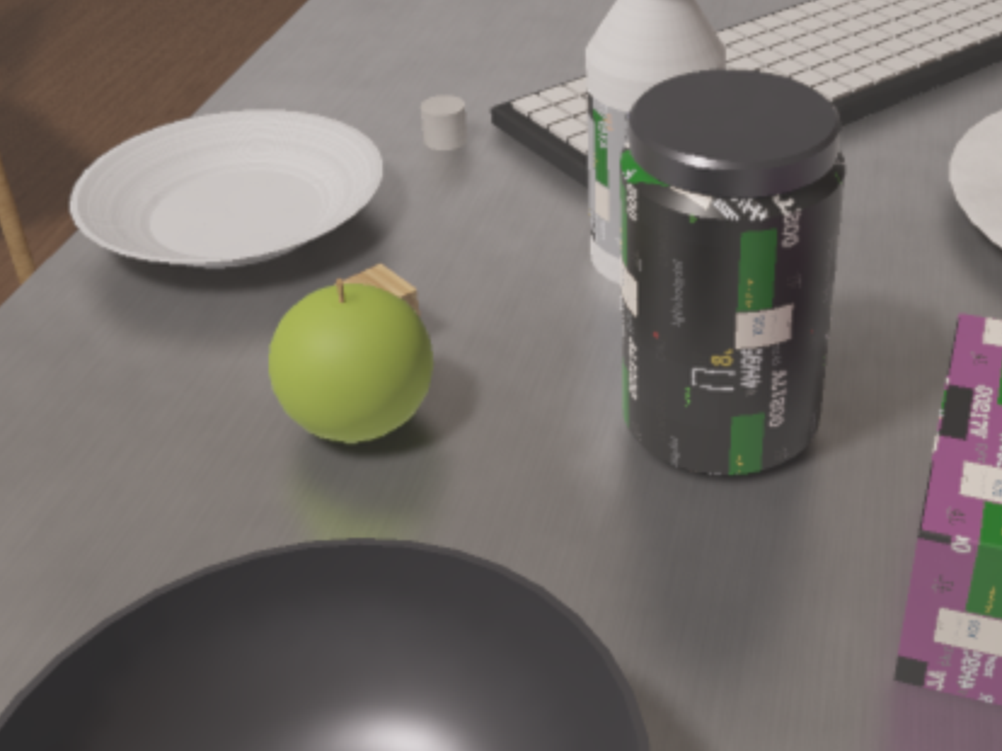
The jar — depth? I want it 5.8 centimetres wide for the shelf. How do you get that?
Physical size ≈ 7.9 cm
Opposite edges: (623, 271), (833, 271)
Size in the image = 833 − 623 = 210 px
Focal length ≈ 1330 px
Depth = focal length × physical size / size in the image = 1330 × 7.9 / 210 = 50.0 cm
